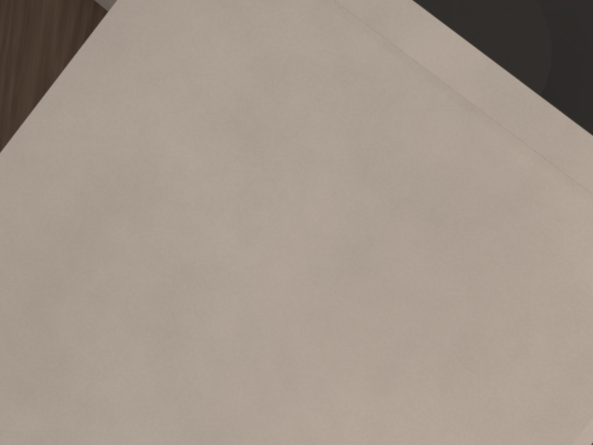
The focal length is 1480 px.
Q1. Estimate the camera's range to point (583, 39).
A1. ~1041 mm

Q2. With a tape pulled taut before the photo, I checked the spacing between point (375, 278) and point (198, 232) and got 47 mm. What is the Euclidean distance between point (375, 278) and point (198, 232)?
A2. 47 mm

